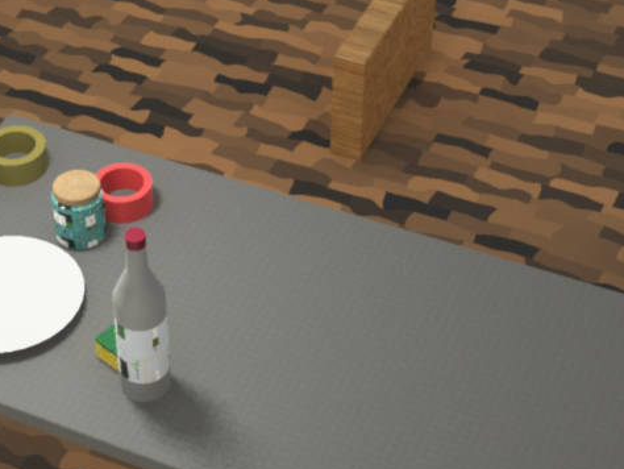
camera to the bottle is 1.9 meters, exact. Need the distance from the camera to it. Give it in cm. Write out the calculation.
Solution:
Distance ≈ 190.0 cm (as stated)
No estimate is needed, so the answer is 190.0 cm.
